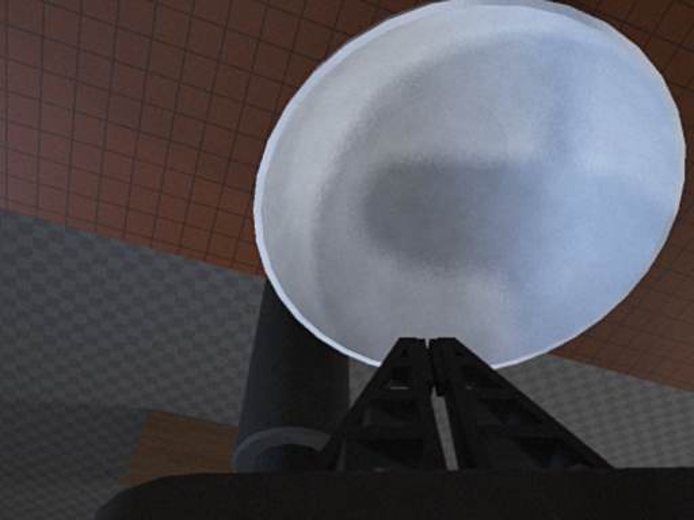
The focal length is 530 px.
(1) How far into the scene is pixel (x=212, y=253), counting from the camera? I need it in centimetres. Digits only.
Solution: 31.5
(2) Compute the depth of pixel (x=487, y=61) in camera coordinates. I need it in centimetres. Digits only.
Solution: 24.4
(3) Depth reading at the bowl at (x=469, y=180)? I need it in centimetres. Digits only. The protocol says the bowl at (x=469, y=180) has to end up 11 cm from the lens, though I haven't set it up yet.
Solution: 28.7
